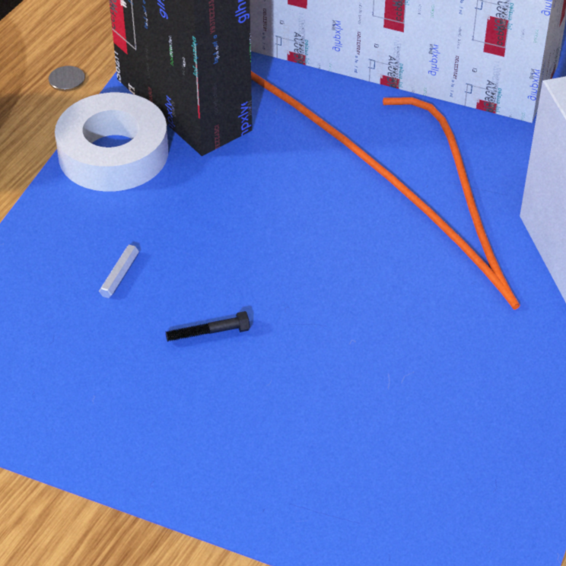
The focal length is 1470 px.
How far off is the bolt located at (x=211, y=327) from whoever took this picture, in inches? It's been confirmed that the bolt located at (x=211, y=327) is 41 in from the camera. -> 41 in from the camera.
